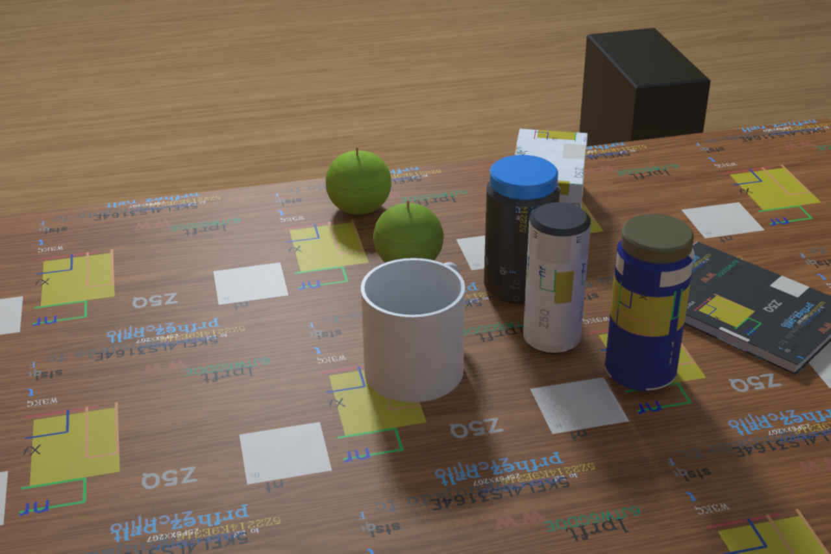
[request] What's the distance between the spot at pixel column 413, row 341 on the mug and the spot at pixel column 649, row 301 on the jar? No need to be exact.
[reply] about 8 inches
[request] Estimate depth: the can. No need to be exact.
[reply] about 40 inches
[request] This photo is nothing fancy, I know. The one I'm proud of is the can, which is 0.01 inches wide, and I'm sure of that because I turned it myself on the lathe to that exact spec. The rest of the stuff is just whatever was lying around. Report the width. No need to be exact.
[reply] I think there's been a mix-up: it looks like 2 inches, not 0.01 inches.
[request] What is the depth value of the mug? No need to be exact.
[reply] about 38 inches
